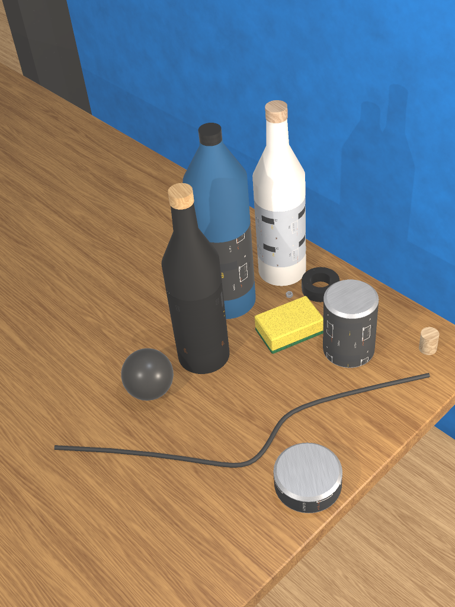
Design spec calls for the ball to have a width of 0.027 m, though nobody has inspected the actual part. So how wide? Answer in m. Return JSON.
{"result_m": 0.071}
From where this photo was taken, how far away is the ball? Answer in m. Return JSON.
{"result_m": 1.099}
